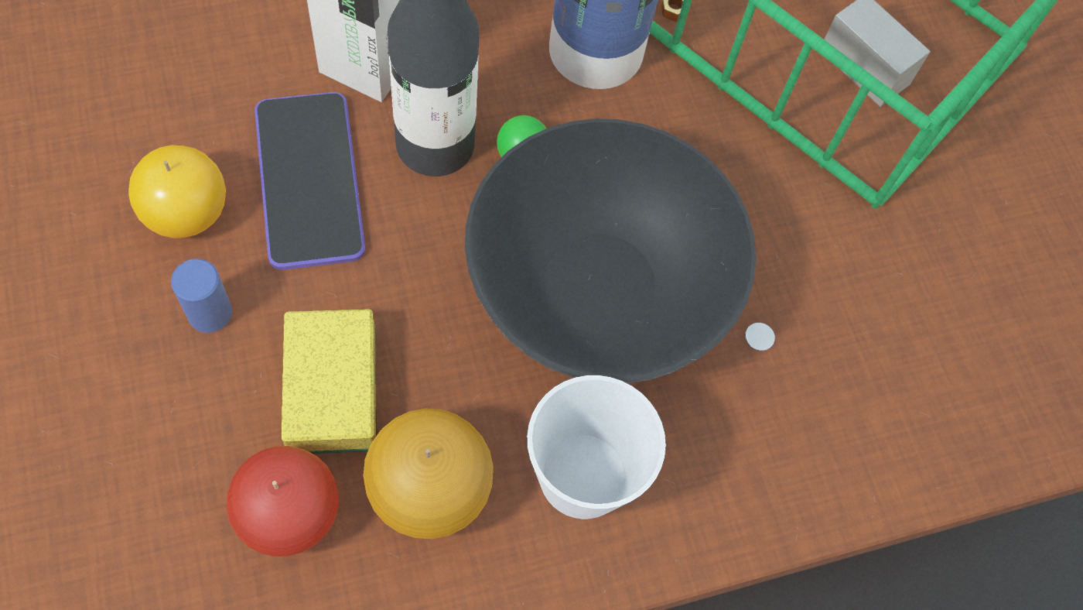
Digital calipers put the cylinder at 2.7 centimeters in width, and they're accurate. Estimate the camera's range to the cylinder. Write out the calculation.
True size = 2.7 cm (as stated)
Endpoints: (181, 306), (222, 285)
Size in the image = sqrt((222 - 181)^2 + (306 - 285)^2) = 46 px
Focal length ≈ 1190 px
Depth = focal length * true size / size in the image = 1190 * 2.7 / 46 = 69.8 cm
